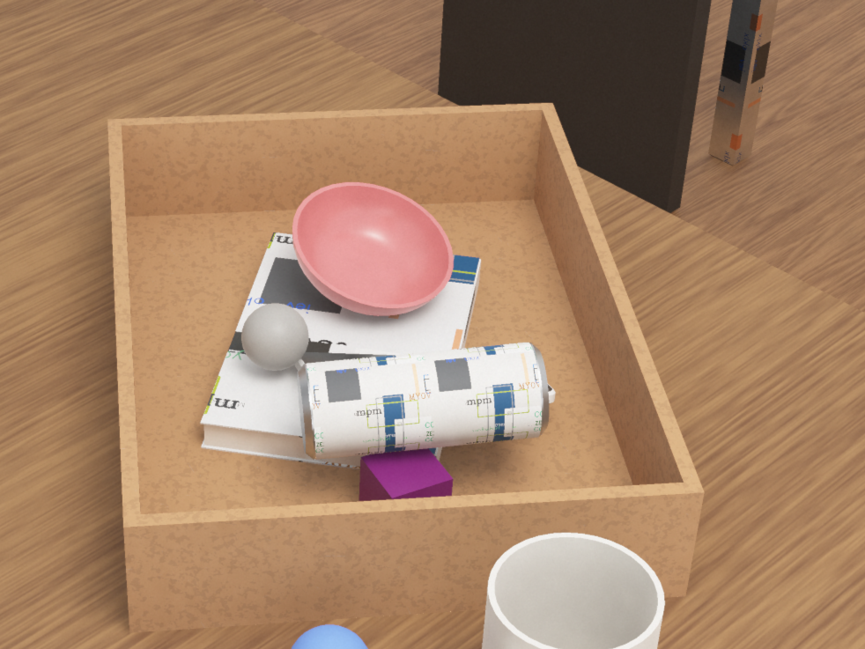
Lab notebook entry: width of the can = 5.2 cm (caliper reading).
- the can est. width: 5.2 cm
